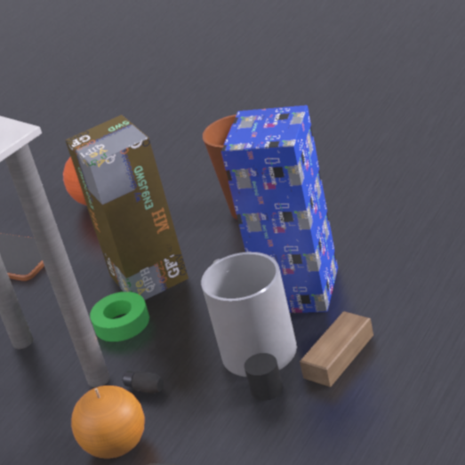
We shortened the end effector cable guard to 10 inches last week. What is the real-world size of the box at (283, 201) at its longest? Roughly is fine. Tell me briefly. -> It's about 8 inches long.
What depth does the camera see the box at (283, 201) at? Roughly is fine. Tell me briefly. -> Close to 42 inches.
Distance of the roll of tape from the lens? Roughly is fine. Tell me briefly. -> Looks like 46 inches.
